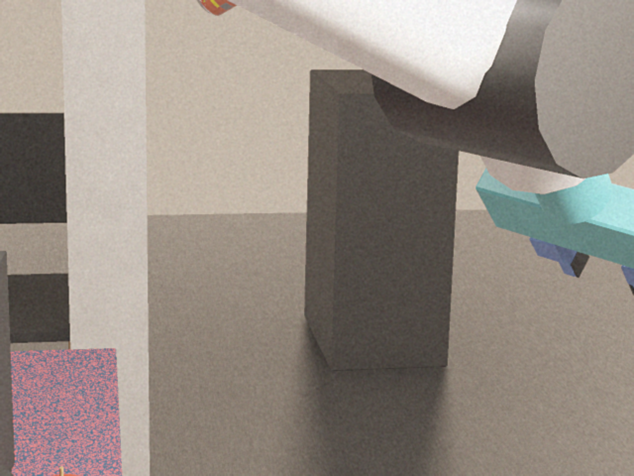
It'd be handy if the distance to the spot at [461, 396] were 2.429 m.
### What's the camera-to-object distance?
3.617 m

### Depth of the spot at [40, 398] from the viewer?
1.121 m

